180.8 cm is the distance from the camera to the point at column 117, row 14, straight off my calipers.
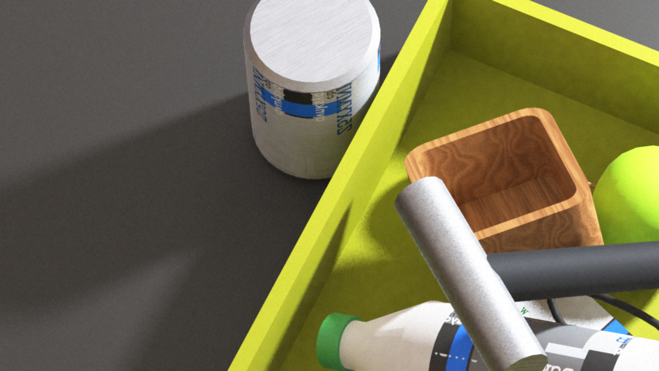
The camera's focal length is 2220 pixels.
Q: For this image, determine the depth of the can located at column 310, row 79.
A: 160.5 cm
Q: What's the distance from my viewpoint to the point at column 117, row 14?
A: 180.8 cm
